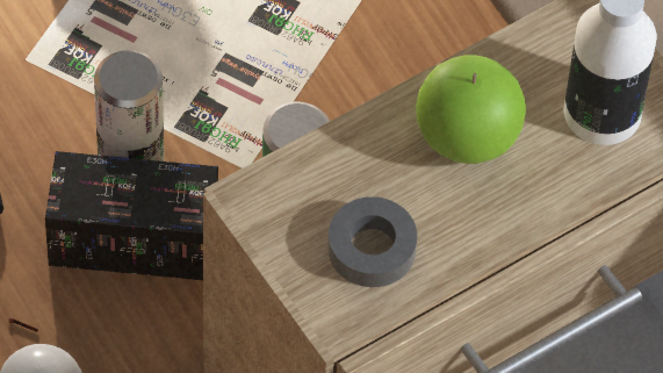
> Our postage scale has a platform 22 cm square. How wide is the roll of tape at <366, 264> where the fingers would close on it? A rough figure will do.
Somewhere near 6 cm.
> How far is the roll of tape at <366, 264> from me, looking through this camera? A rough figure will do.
The camera is 239 cm from the roll of tape at <366, 264>.
